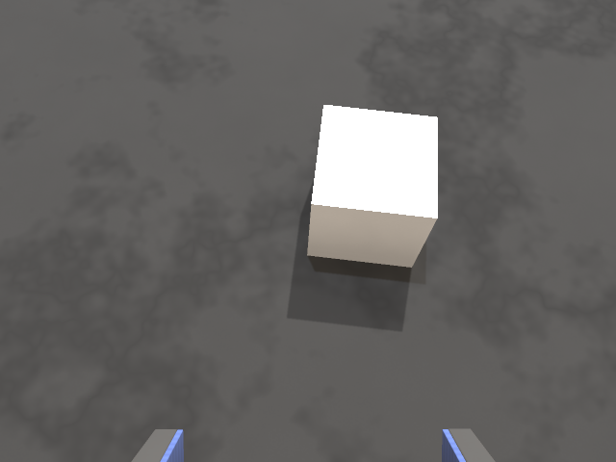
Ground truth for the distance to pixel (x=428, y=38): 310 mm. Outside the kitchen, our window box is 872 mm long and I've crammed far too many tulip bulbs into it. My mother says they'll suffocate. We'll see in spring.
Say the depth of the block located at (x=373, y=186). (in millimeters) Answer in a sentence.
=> The depth is 211 mm.
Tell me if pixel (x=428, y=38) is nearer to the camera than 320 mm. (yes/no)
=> yes
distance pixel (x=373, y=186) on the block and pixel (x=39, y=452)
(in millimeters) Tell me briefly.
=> Straight line: 161 mm.
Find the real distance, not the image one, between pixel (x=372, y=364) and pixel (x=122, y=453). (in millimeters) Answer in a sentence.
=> I get 103 mm.
